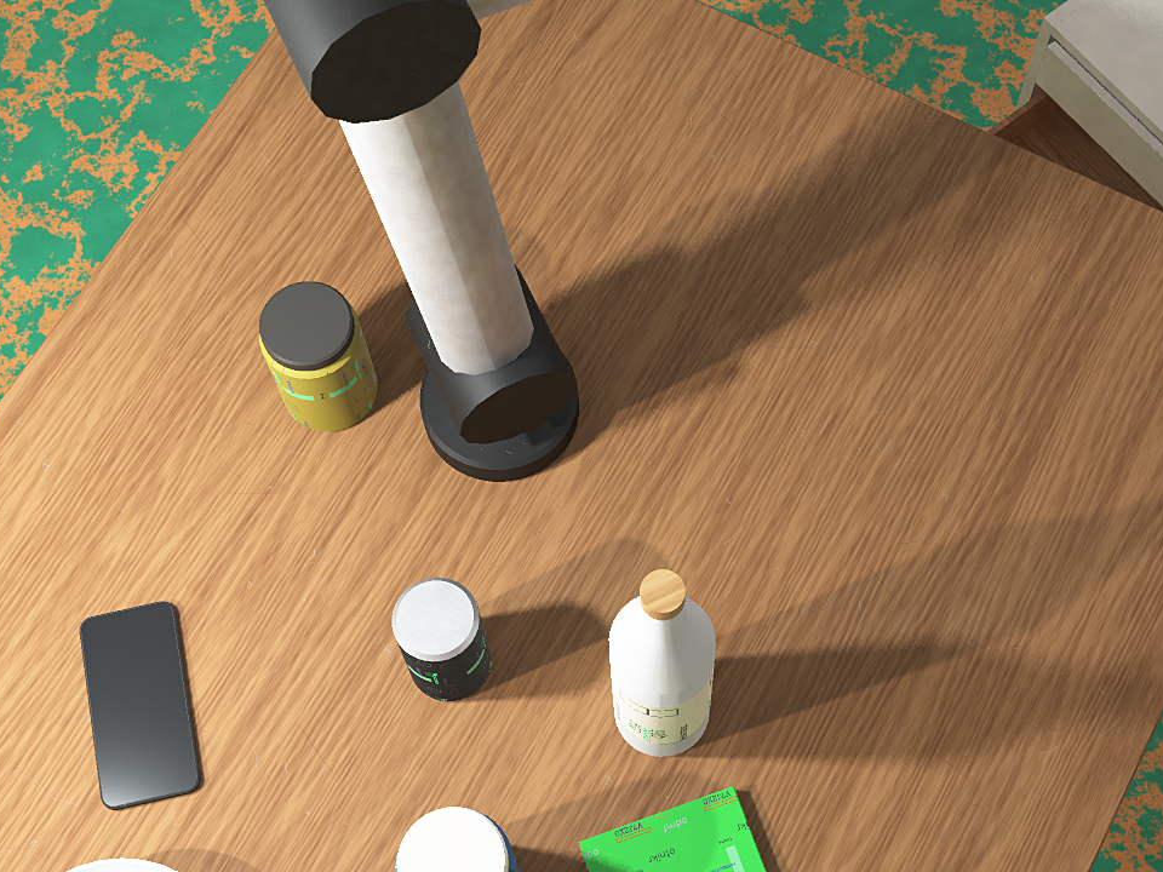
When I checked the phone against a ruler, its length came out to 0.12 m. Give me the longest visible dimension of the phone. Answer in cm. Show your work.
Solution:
Real span: about 12.0 cm (given)
So the length is 12.0 cm.
